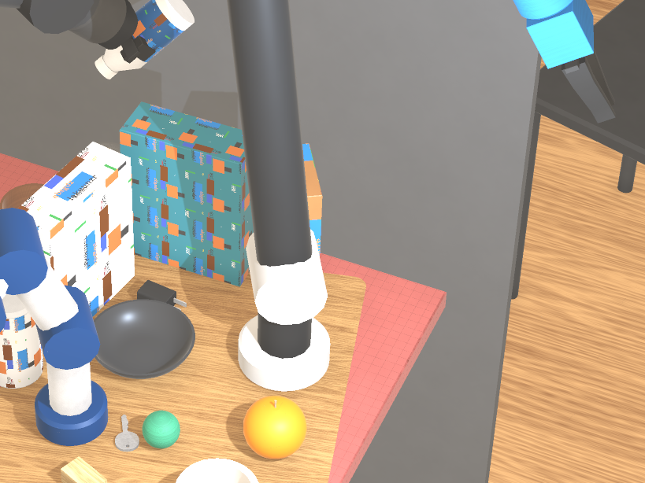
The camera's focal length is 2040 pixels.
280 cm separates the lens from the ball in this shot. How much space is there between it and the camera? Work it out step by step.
Depth = 280.0 cm (given)
So the depth is 280.0 cm.
